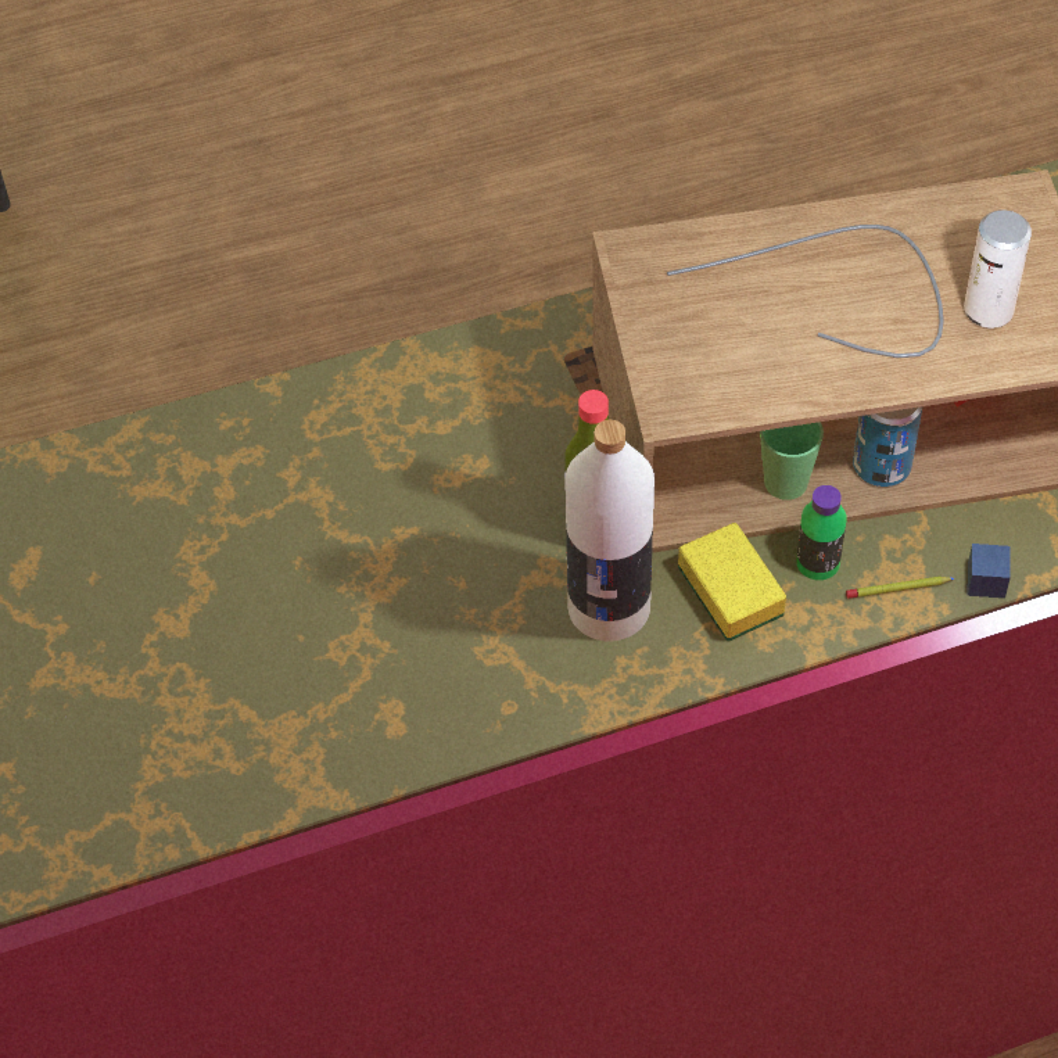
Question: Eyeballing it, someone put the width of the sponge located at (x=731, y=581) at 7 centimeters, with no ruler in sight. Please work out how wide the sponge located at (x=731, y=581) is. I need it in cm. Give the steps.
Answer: Distance from the camera ~ 258.1 cm
Opposite edges: (701, 601), (762, 561)
Apparent size = sqrt((762 - 701)**2 + (601 - 561)**2) = 73 px
Focal length ~ 2440 px
Actual size = distance from the camera * apparent size / focal length = 258.1 * 73 / 2440 = 7.7 cm
